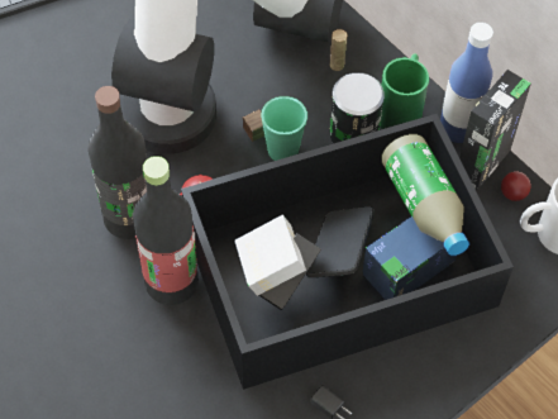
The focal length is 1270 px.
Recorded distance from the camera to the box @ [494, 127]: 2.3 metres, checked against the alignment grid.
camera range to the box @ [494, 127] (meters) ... 2.3
